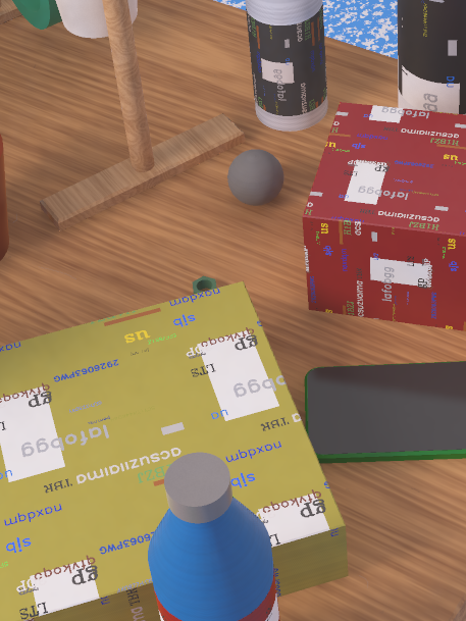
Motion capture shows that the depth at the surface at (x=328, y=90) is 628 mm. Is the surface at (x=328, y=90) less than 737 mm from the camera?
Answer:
yes
